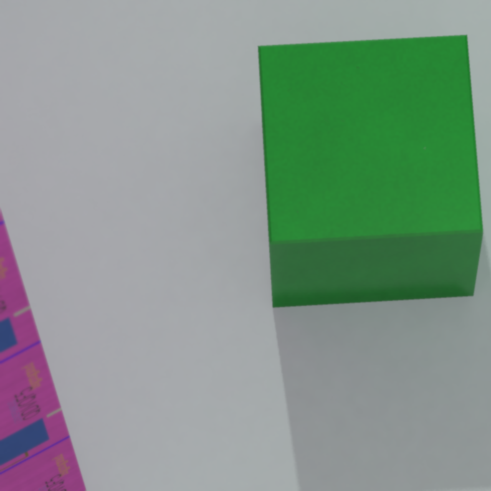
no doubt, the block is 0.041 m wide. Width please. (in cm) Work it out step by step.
Actual size = 4.1 cm, as given
No estimate is needed, so the answer is 4.1 cm.
